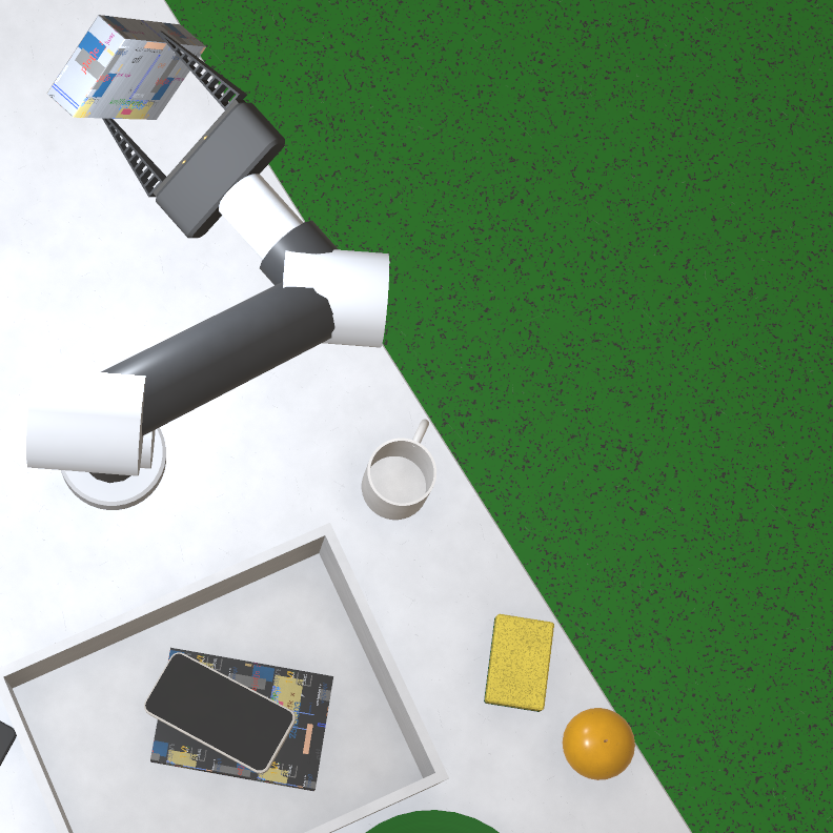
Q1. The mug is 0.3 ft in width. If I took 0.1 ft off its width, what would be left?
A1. 0.2 ft

